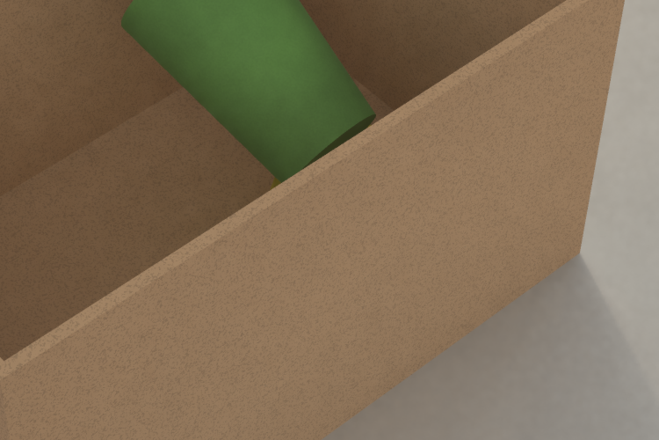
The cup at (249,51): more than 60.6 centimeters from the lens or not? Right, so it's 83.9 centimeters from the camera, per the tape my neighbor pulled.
Yes.
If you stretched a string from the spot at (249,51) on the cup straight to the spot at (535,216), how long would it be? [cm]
14.3 centimeters.
